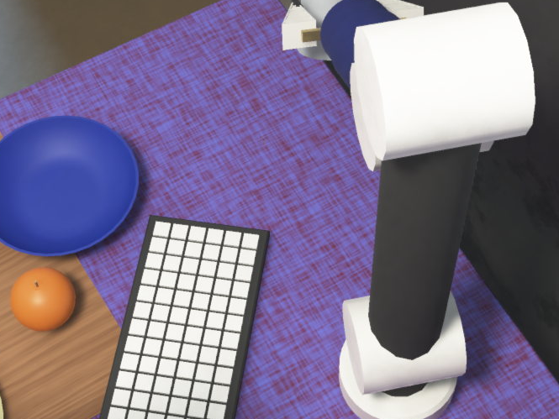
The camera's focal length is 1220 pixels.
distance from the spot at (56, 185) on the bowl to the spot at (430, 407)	0.473 m.
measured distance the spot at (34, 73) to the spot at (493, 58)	1.818 m.
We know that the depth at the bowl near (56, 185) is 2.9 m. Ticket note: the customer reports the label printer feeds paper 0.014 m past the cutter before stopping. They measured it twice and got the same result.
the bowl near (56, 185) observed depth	2.9 m.
